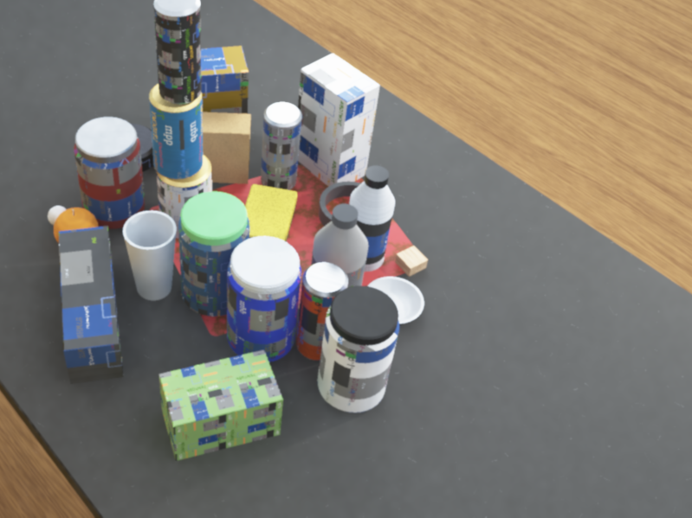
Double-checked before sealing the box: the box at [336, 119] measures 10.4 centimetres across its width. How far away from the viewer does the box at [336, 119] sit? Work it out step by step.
Actual span = 10.4 cm, as given
Endpoints: (301, 117), (373, 123)
Span in the image = sqrt((373 - 301)**2 + (123 - 117)**2) = 72 px
Focal length ~ 910 px
Depth = focal length * actual span / span in the image = 910 * 10.4 / 72 = 131.4 cm
